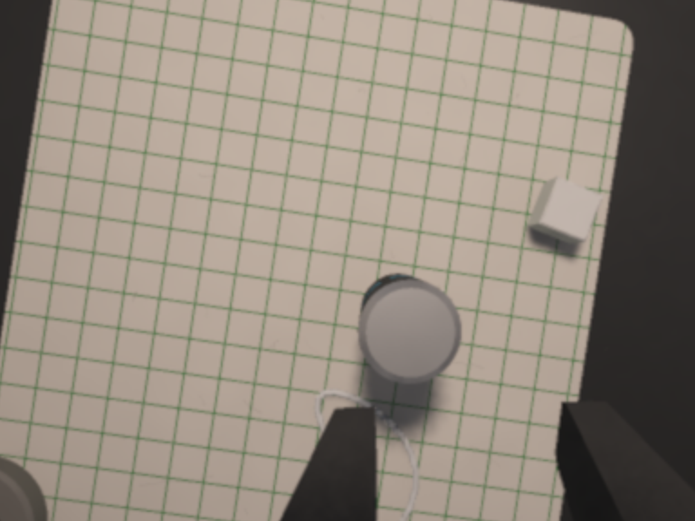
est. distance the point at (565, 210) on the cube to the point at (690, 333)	0.142 m
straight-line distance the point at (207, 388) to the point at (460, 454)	0.189 m
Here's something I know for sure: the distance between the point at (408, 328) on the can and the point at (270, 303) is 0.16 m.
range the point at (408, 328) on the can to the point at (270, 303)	0.16 m
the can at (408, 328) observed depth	0.298 m
